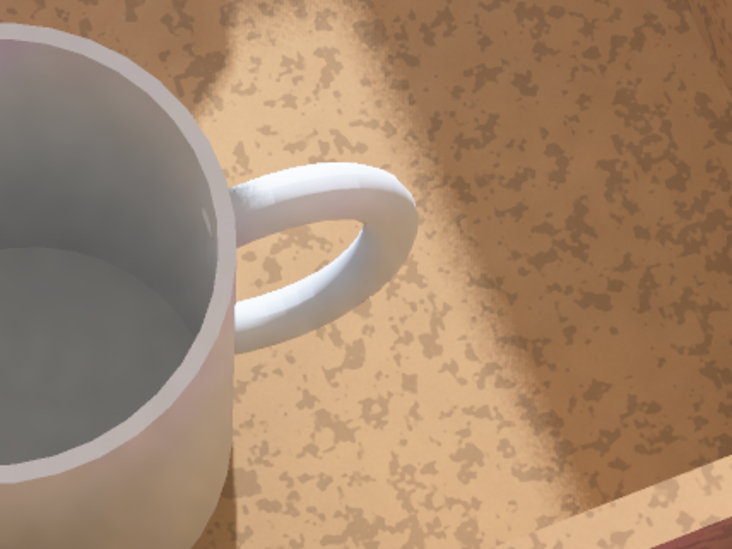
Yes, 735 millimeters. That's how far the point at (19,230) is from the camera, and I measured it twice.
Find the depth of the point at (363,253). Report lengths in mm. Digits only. 687
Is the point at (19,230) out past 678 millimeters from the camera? Yes.
